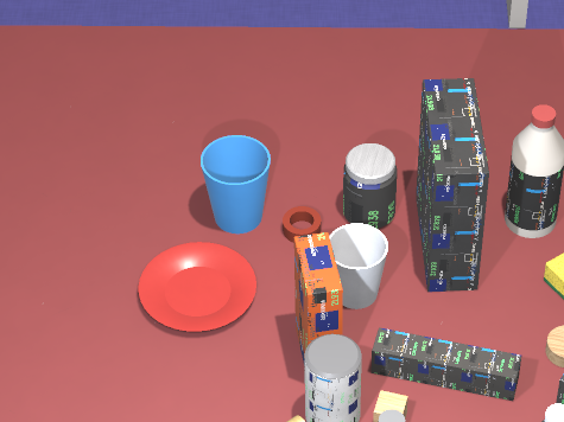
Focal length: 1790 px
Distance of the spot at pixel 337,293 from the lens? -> It's 2.07m away.
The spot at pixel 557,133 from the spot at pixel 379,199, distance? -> Approximately 0.25m.
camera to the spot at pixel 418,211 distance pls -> Looks like 2.37m.
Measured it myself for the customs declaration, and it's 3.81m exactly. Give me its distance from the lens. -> You said it's 3.81m.
